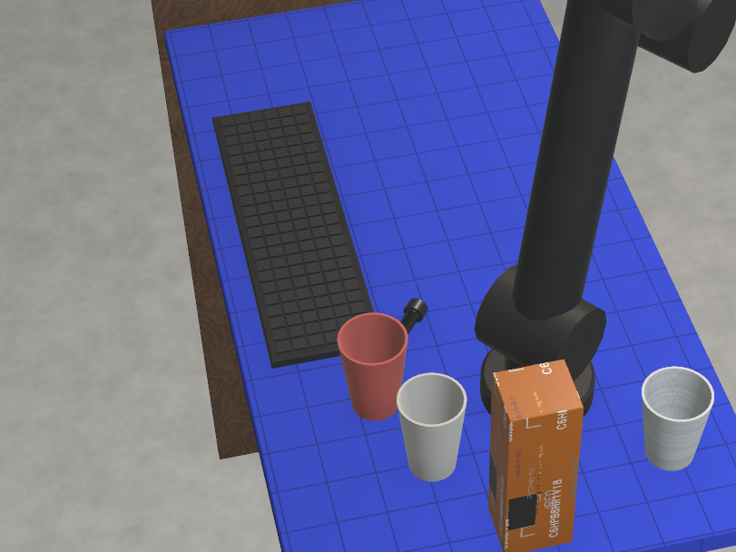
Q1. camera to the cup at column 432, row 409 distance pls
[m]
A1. 1.91 m

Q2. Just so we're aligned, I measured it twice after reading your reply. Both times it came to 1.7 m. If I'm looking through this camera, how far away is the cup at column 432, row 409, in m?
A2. 1.7 m

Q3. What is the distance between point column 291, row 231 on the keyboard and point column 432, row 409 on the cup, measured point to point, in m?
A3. 0.32 m

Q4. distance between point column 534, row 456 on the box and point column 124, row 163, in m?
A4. 1.88 m

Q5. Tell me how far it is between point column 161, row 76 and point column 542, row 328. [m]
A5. 1.94 m

